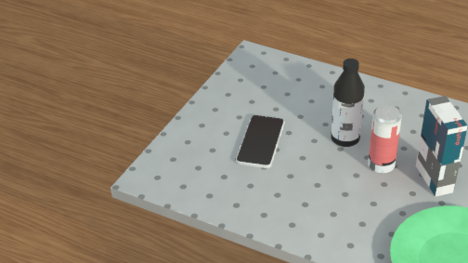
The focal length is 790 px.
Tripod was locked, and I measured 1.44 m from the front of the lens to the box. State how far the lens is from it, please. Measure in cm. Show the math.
Distance from the camera ≈ 144.0 cm (your figure)
So the depth is 144.0 cm.
